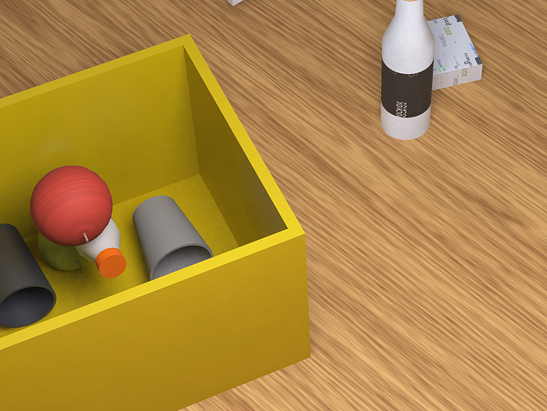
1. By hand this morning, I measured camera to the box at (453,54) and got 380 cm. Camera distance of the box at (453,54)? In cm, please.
380 cm
